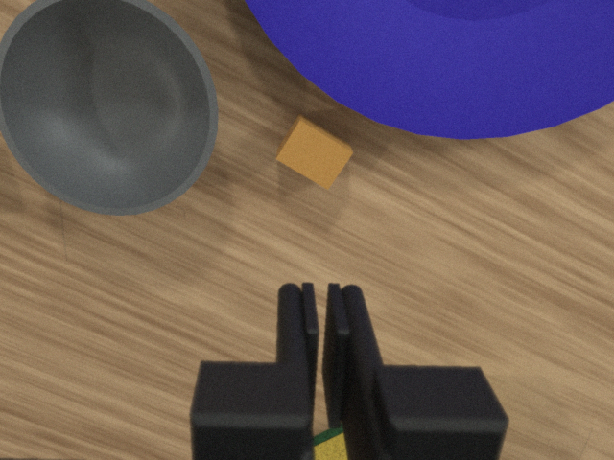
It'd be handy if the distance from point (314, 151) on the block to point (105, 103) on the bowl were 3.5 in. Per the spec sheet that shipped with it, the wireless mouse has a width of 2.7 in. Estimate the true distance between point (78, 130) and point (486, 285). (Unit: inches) Between point (78, 130) and point (486, 285), the distance is 7.5 in.
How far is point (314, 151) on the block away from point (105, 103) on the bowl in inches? Measured point to point, point (314, 151) on the block and point (105, 103) on the bowl are 3.3 in apart.
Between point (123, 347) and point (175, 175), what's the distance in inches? The 3D distance between point (123, 347) and point (175, 175) comes to 4.1 in.
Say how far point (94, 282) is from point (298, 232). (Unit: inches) From point (94, 282) to point (298, 232) it is 3.9 in.
